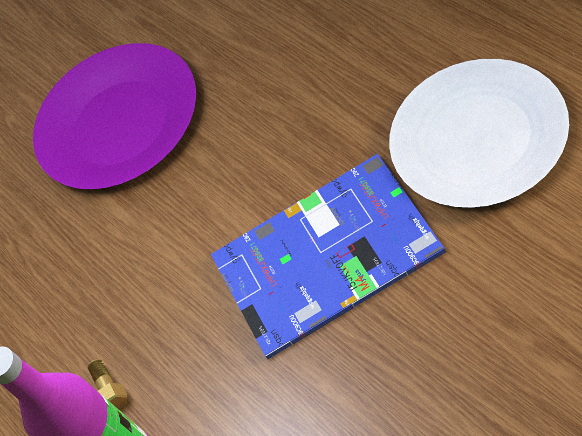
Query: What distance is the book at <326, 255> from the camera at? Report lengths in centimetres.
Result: Approx. 133.1 centimetres.
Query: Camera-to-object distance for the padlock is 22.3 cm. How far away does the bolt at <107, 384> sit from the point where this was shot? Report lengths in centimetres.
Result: Approx. 130.6 centimetres.
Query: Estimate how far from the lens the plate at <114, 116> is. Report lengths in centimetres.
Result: Approx. 155.7 centimetres.
